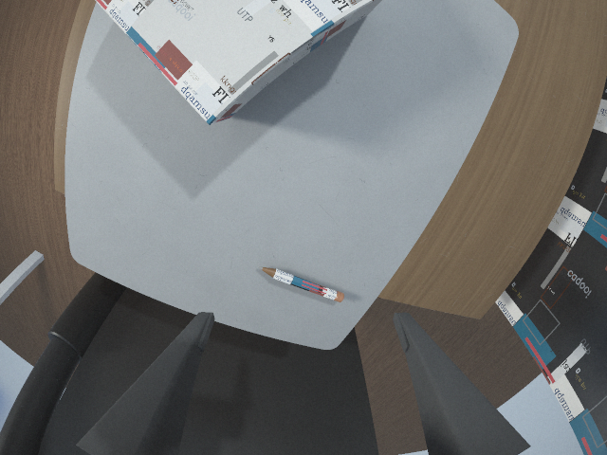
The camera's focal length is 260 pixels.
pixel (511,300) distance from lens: 34.5cm
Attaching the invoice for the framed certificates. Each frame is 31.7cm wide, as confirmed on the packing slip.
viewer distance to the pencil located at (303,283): 22.9cm
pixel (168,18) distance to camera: 9.6cm
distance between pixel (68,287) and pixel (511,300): 220.9cm
